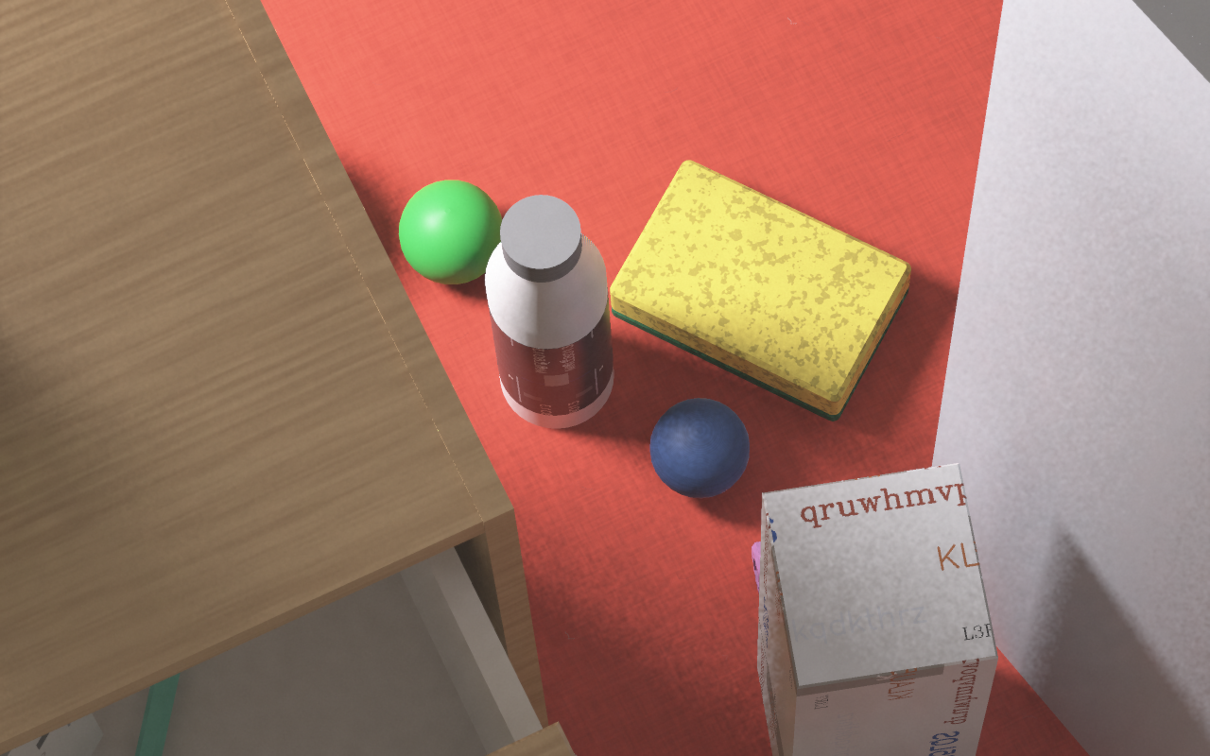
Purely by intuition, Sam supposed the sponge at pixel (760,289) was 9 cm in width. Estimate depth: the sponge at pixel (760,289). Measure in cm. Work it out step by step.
Real size ~ 7.1 cm
Edges: (721, 367), (797, 210)
Size in the image = sqrt((797 - 721)**2 + (367 - 210)**2) = 174 px
Focal length ~ 3660 px
Distance = focal length * real size / size in the image = 3660 * 7.1 / 174 = 149.3 cm
